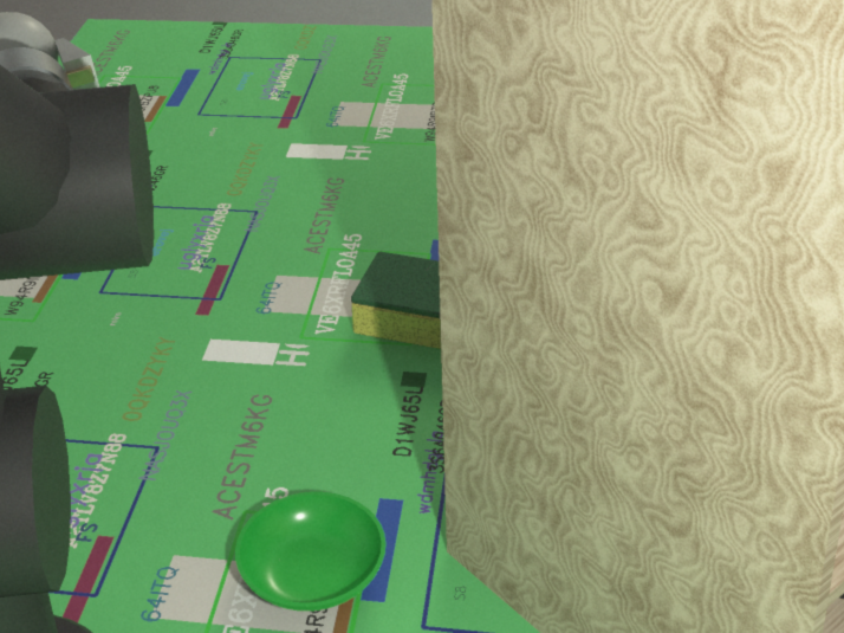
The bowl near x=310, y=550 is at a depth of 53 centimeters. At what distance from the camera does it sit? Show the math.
Depth = 53.0 cm (given)
There's nothing to calculate: the depth is 53.0 cm.
